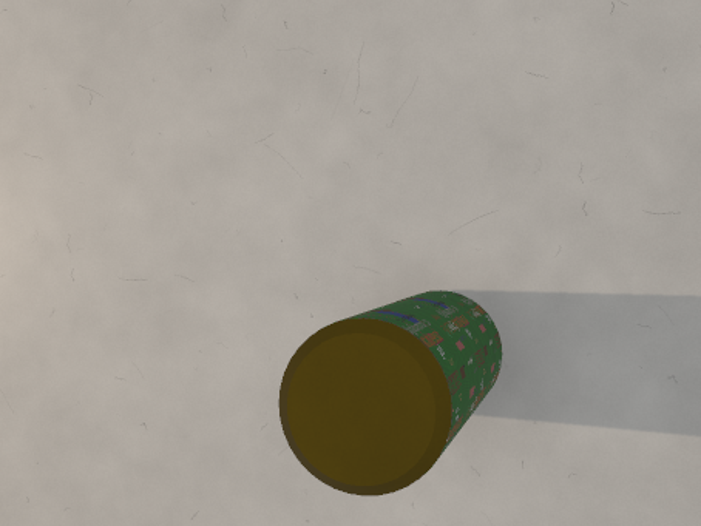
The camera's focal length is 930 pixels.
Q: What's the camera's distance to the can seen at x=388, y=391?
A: approx. 27cm
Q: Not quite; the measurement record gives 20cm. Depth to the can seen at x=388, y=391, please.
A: 20cm
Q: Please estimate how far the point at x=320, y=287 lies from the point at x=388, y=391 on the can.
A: approx. 11.1cm
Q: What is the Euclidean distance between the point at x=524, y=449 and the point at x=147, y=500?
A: approx. 13.2cm
